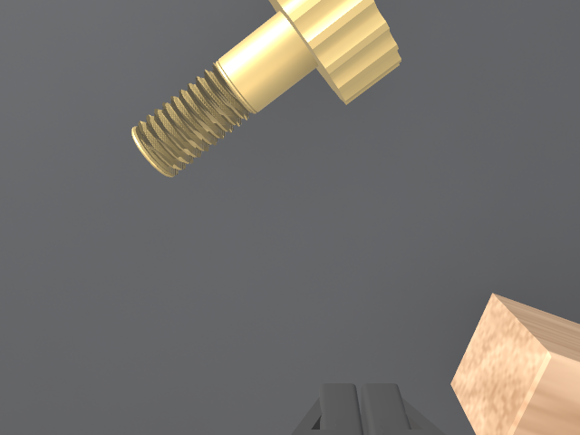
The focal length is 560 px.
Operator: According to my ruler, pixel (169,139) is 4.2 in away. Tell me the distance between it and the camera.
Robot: 4.2 in
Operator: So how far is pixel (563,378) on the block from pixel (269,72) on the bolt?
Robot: about 3 in
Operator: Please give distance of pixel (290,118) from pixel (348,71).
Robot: about 1.1 in
